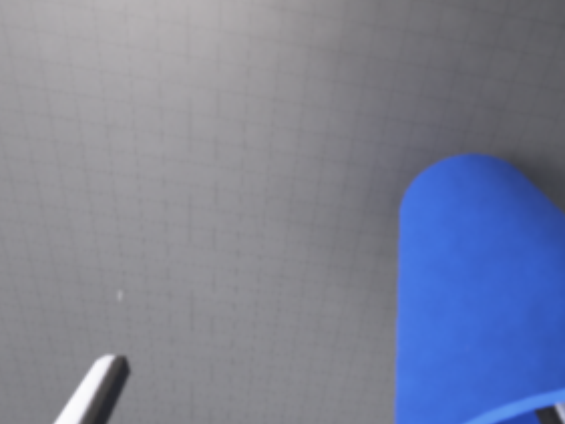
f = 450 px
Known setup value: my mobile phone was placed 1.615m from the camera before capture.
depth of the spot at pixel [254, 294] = 0.206m
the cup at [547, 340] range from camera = 0.073m
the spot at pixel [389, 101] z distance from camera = 0.151m
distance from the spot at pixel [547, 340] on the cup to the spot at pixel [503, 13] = 0.105m
